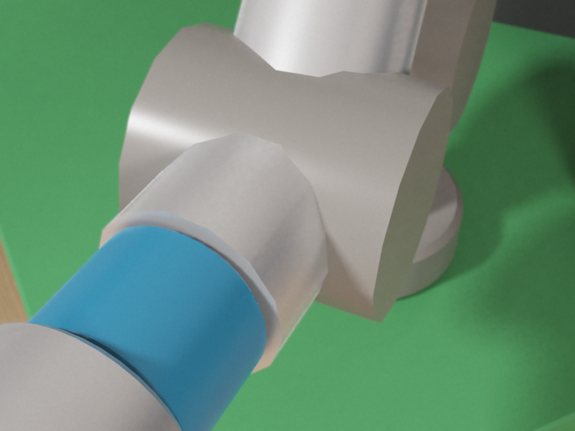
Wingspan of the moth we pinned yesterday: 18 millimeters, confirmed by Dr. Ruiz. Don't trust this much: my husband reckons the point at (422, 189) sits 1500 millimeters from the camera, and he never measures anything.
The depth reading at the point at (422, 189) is 318 millimeters.
